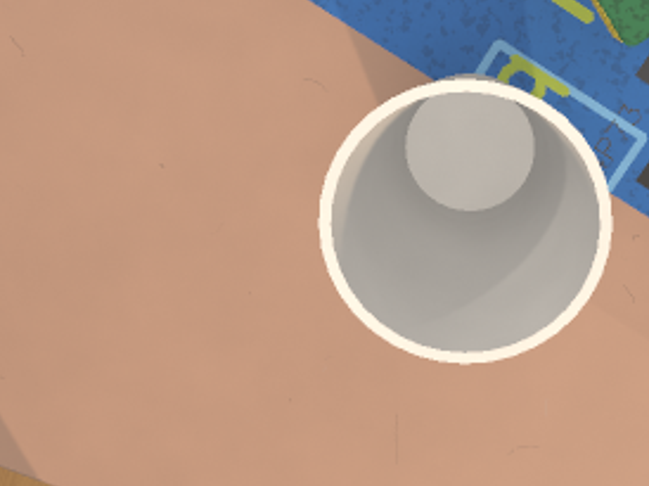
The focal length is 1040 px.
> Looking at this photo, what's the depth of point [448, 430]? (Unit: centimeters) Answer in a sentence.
It's 39.8 cm away.
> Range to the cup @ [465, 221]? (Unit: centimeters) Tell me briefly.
35.7 cm from the camera.
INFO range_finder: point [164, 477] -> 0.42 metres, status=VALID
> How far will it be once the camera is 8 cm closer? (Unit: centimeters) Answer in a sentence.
That would be 34 cm.
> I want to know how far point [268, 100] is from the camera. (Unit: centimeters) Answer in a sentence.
It's 37.4 cm away.
